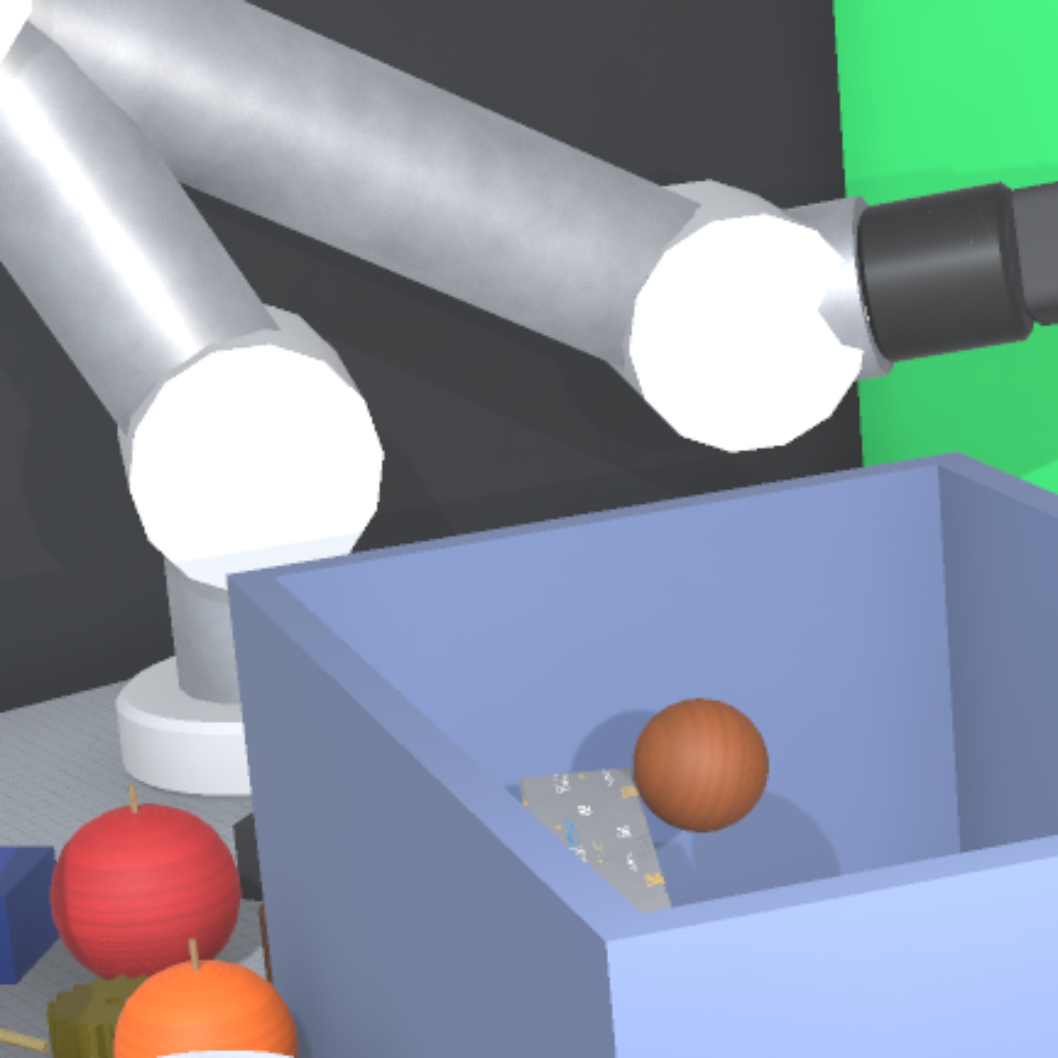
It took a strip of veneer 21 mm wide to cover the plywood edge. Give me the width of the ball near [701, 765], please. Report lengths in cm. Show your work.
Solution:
Depth ≈ 107.9 cm
Edges: (633, 765), (767, 765)
Apparent span = 767 − 633 = 134 px
Focal length ≈ 3430 px
True span = depth × apparent span ÷ focal length = 107.9 × 134 ÷ 3430 = 4.2 cm
